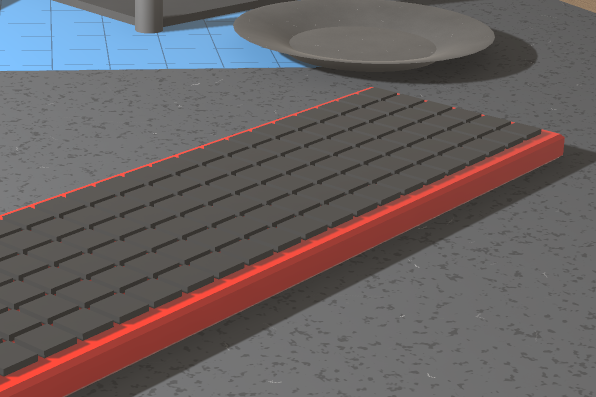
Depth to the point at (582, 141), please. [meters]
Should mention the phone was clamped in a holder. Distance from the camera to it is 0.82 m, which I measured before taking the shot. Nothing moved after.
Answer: 0.82
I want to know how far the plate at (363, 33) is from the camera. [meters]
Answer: 1.015
